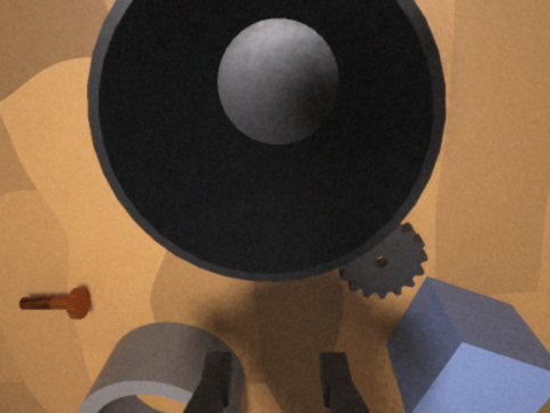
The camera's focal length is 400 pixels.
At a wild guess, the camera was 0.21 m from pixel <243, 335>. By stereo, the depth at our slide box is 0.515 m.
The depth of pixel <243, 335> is 0.261 m.
